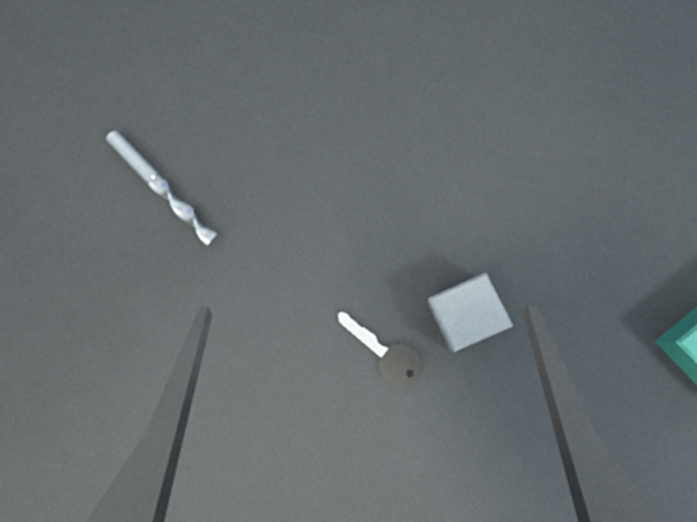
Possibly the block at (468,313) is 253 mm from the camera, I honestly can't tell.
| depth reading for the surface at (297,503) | 236 mm |
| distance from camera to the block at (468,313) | 217 mm |
